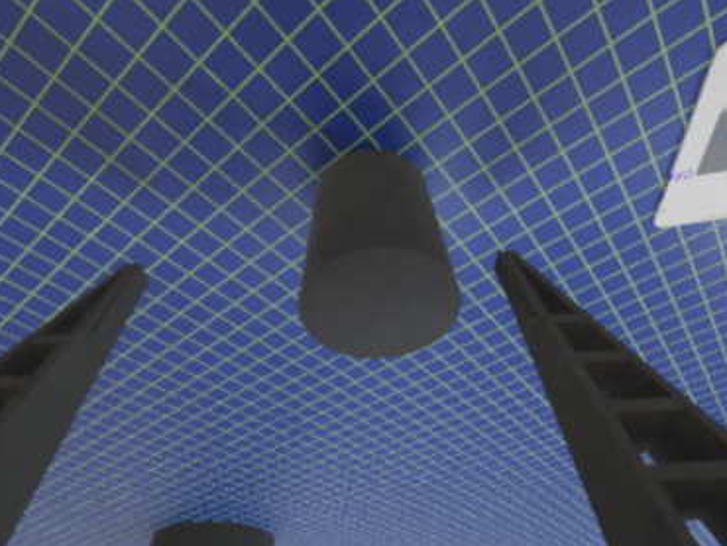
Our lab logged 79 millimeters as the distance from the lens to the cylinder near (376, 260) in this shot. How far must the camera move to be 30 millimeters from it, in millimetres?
49 millimeters.
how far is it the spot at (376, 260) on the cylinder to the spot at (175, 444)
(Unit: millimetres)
About 220 millimeters.
